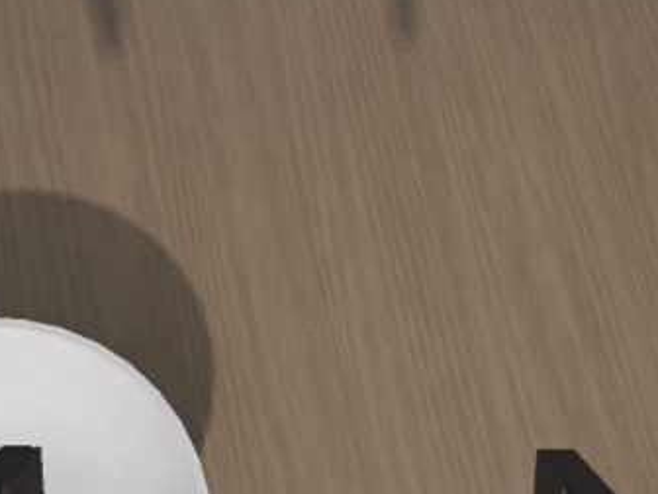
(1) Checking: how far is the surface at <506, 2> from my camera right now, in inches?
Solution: around 13.3 inches
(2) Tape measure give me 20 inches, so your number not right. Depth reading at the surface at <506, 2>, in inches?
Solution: 20 inches
